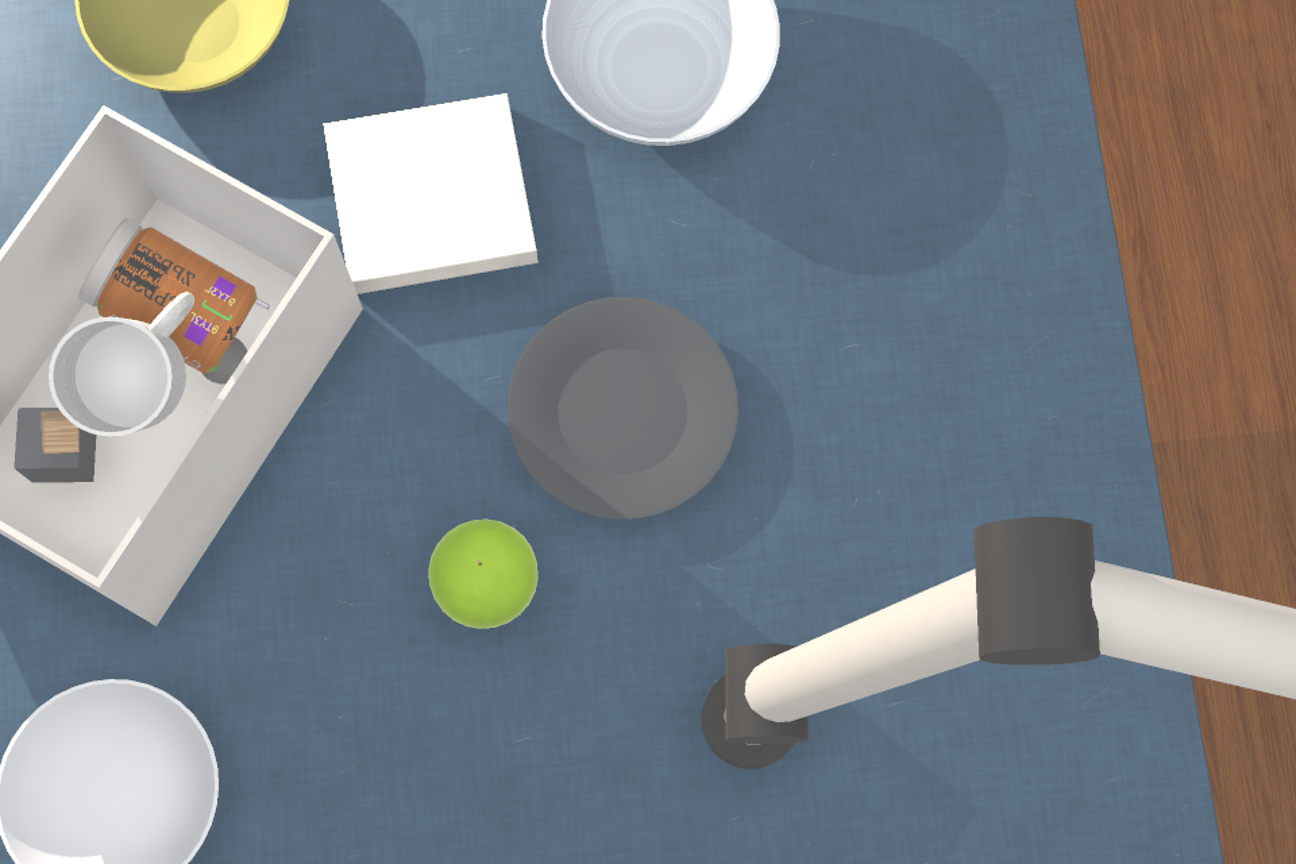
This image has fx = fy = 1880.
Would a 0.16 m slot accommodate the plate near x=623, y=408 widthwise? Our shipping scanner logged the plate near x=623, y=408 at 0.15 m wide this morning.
yes
